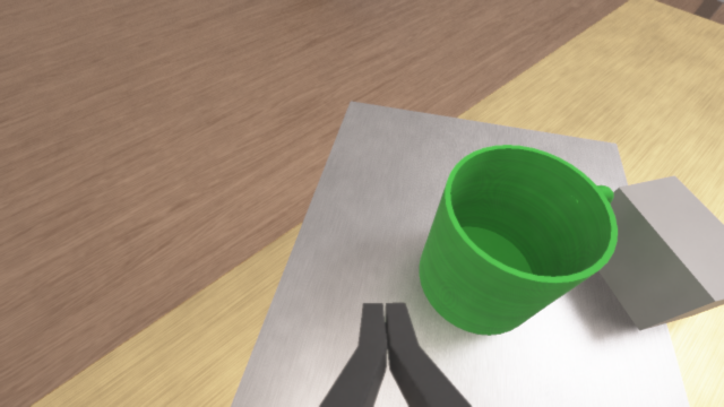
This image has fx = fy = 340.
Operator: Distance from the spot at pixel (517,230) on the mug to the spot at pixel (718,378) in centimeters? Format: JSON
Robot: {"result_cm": 15.6}
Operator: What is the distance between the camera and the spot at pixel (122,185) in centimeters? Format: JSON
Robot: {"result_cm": 118.1}
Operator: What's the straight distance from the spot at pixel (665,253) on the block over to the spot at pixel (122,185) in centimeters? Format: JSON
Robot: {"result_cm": 141.4}
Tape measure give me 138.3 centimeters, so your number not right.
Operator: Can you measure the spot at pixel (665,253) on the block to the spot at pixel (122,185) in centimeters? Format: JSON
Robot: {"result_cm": 138.3}
